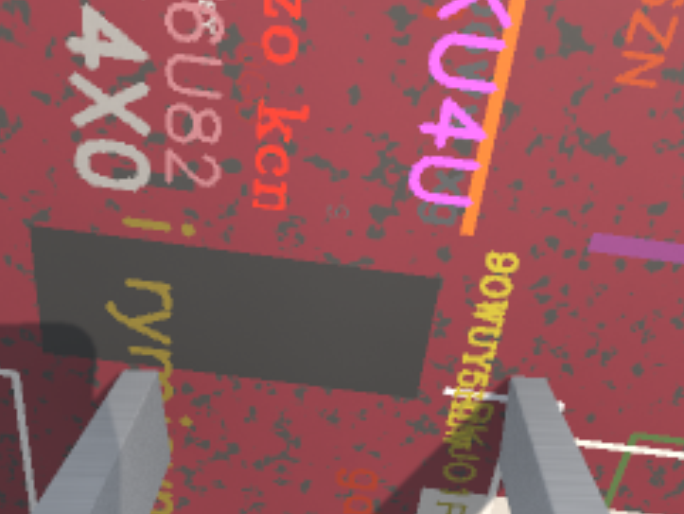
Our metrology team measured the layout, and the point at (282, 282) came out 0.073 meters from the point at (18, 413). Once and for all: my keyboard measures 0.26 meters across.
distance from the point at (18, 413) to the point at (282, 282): 0.073 meters
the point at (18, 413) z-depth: 0.159 meters
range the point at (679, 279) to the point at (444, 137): 0.057 meters
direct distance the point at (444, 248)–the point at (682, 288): 0.049 meters
